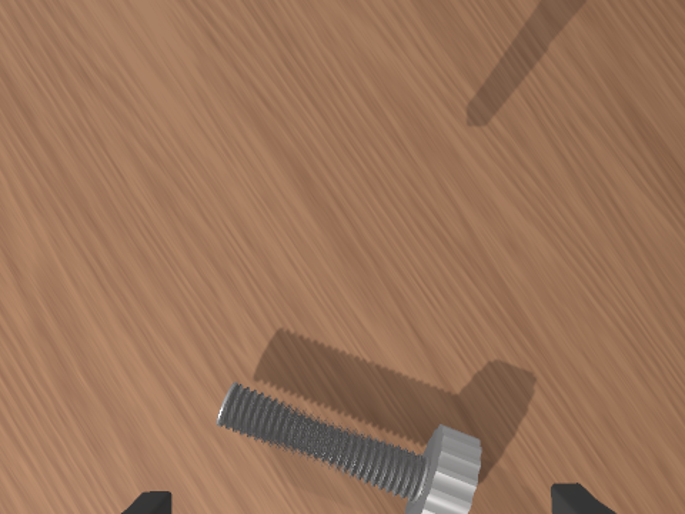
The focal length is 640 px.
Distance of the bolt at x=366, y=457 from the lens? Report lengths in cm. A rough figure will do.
~26 centimeters
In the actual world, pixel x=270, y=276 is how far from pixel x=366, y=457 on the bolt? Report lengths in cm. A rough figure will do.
~9 centimeters
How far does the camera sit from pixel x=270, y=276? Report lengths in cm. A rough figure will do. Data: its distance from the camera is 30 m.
I think there's been a mix-up: it looks like 30 centimeters, not 30 m.
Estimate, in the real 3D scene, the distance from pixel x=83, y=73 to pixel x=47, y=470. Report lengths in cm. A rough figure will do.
~18 centimeters
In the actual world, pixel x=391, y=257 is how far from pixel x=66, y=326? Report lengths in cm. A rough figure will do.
~15 centimeters
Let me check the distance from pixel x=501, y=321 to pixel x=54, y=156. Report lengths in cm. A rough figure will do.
~22 centimeters
